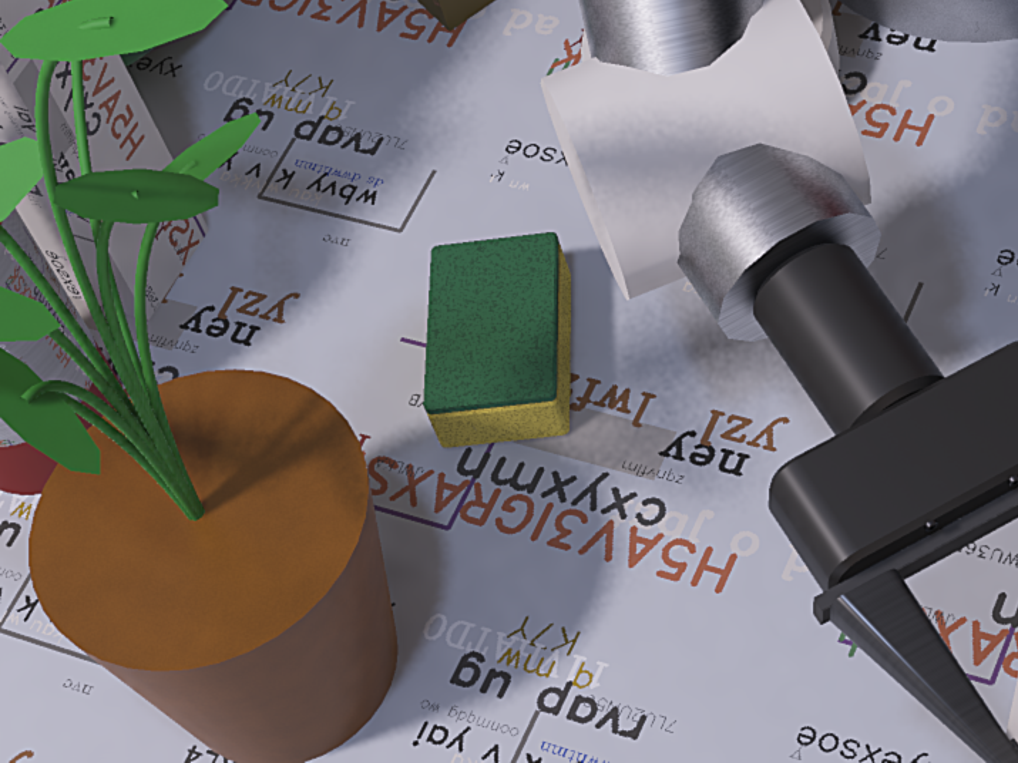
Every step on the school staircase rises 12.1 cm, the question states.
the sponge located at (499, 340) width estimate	6.3 cm
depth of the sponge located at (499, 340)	115.6 cm
